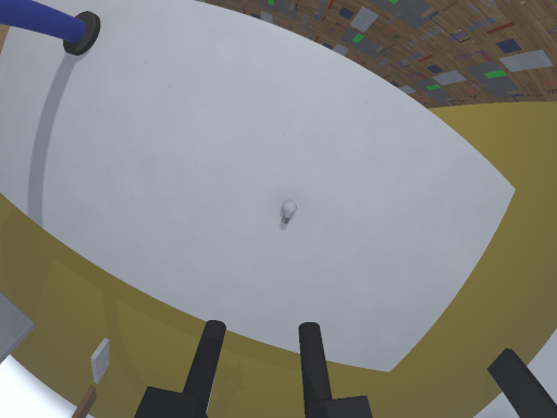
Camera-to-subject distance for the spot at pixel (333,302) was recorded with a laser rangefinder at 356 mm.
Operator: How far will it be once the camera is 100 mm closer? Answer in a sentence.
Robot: It works out to 256 mm.
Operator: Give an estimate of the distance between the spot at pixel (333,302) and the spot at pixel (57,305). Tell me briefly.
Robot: Straight line: 1883 mm.
